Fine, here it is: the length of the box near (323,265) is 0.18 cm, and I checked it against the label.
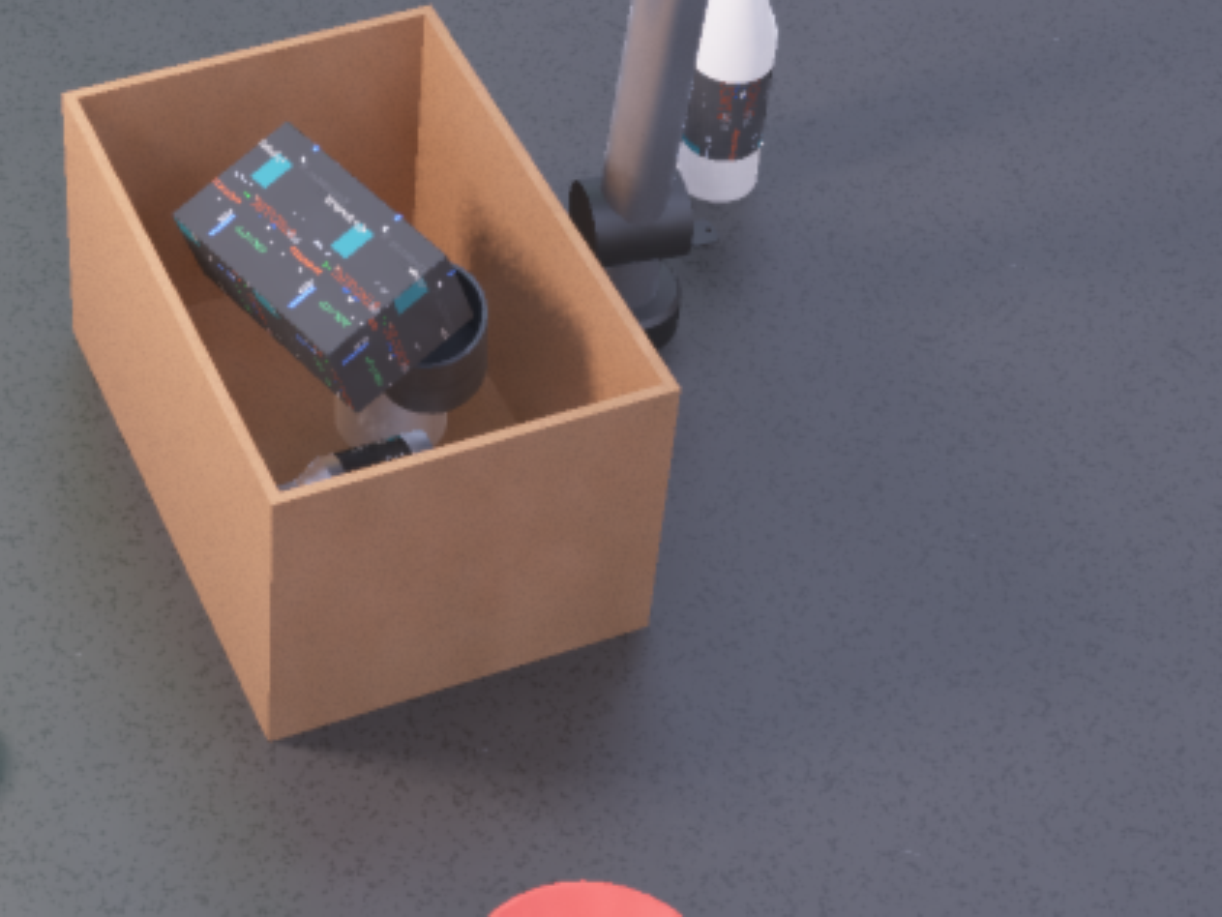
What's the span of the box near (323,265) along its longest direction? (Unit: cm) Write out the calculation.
0.18 cm can't be right, so I'll go by the picture.
Depth ~ 203.2 cm
Opposite edges: (224, 172), (423, 355)
Apparent size = sqrt((423 - 224)**2 + (355 - 172)**2) = 270 px
Focal length ~ 3250 px
Real size = depth * apparent size / focal length = 203.2 * 270 / 3250 = 16.9 cm
